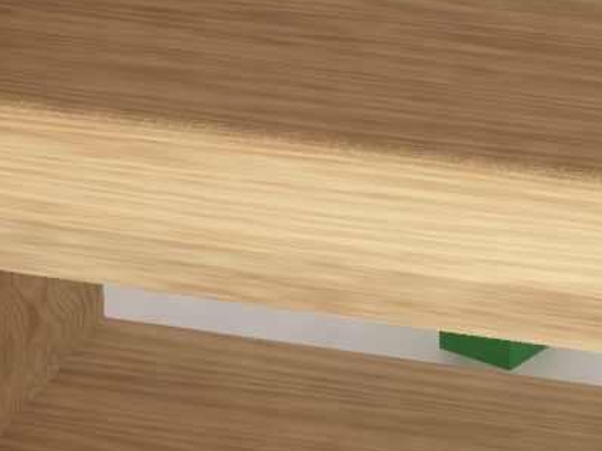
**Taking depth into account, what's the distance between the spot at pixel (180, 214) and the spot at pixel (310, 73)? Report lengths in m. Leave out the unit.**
0.11

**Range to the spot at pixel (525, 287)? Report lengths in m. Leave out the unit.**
1.43

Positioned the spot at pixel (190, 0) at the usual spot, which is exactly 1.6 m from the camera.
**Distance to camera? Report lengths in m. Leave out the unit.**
1.6

